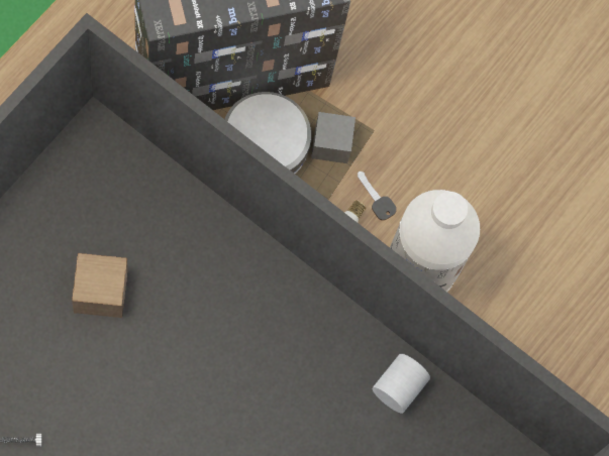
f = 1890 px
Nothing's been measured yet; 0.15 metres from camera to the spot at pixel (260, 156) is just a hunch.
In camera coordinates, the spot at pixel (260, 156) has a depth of 1.64 metres.
